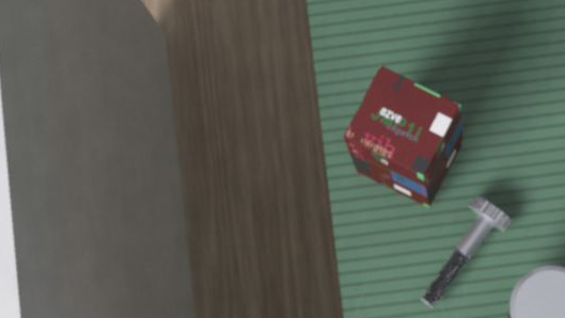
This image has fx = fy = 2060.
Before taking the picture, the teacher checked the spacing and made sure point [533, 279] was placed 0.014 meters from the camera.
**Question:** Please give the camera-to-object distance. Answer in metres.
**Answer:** It looks closer to 1.63 meters, so I'd double-check that 0.014 meters.

